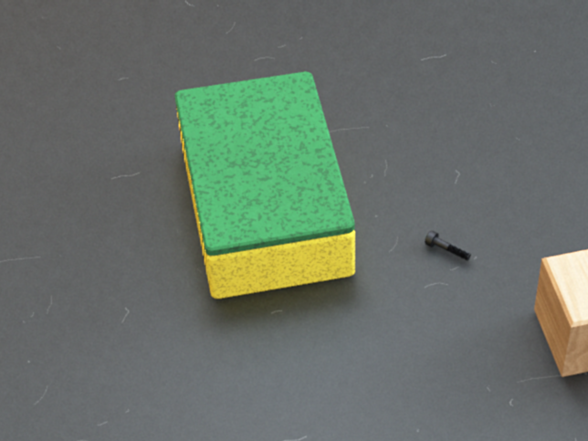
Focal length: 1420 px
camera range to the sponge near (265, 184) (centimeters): 66.1
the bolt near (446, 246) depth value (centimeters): 68.1
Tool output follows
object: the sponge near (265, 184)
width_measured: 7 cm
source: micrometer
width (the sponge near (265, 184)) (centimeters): 7
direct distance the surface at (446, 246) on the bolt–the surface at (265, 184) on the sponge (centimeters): 9.2
